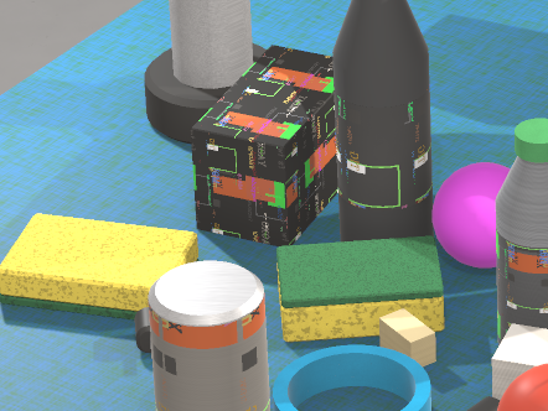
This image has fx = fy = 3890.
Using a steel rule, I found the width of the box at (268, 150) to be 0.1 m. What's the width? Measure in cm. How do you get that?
Real size = 10.0 cm (from the question)
No estimate is needed, so the answer is 10.0 cm.
